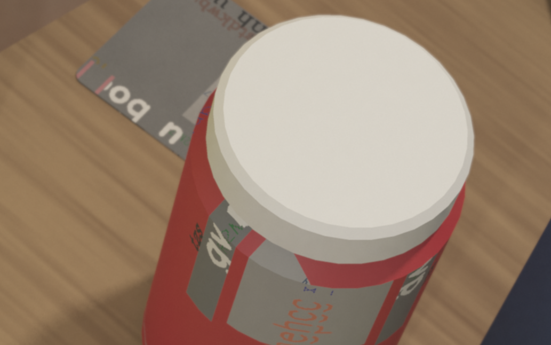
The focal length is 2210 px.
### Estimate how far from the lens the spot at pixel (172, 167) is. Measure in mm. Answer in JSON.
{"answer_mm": 631}

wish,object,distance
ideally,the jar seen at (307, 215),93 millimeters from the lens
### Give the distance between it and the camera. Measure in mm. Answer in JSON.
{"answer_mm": 491}

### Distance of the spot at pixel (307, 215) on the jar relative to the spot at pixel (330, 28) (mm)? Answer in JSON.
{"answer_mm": 52}

